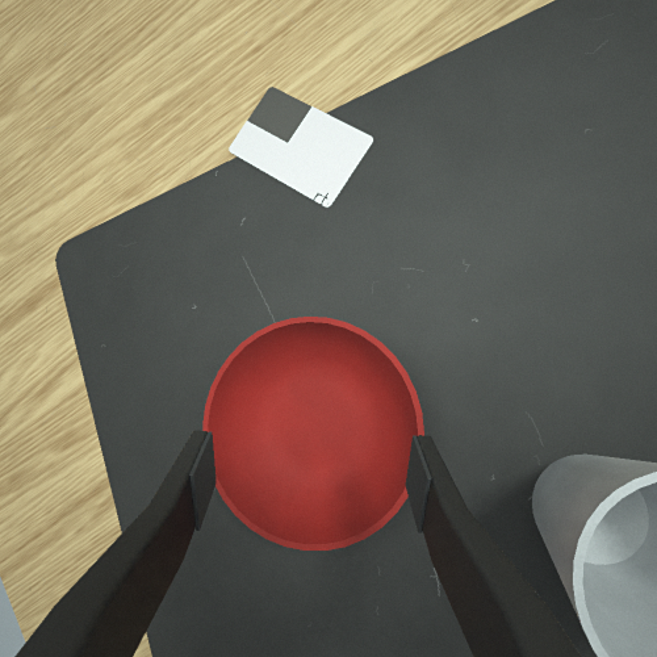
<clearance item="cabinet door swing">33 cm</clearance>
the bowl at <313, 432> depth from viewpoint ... 22.2 cm
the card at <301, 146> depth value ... 24.8 cm
